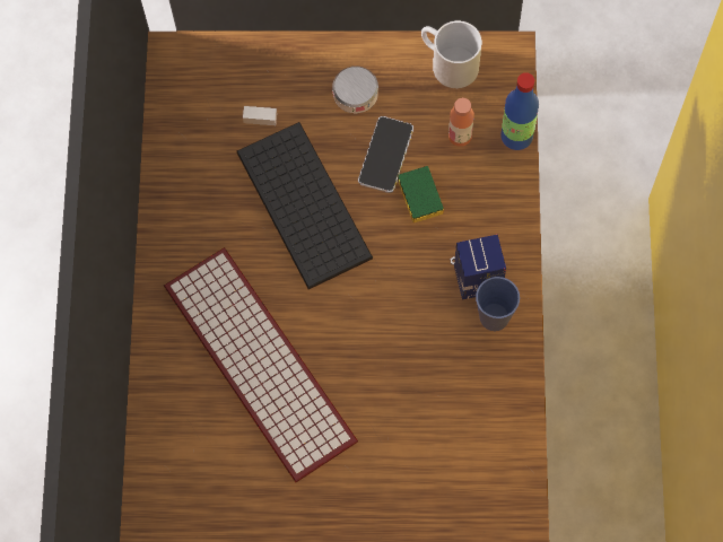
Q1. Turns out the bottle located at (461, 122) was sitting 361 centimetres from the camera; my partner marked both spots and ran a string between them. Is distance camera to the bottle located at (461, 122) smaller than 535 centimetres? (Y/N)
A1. Y

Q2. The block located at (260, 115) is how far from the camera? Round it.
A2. The depth is 372 centimetres.

